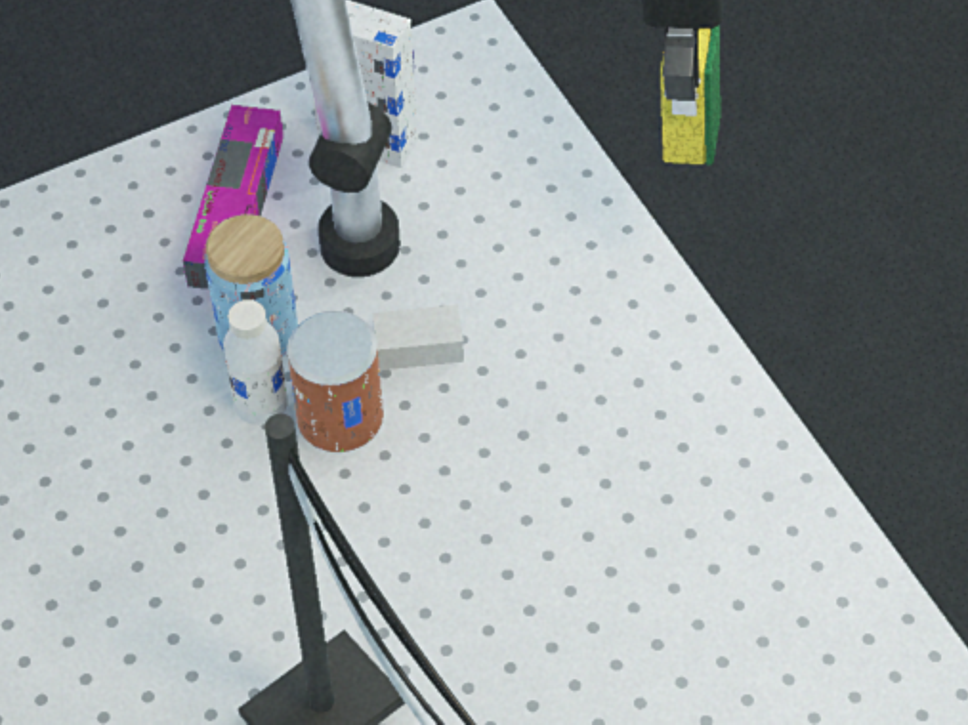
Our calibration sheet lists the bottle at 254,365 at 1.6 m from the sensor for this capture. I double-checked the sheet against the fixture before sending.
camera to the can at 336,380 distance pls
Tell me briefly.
1.6 m from the camera.
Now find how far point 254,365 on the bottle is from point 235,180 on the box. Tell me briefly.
Straight line: 0.2 m.
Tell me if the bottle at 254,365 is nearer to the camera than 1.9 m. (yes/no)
yes
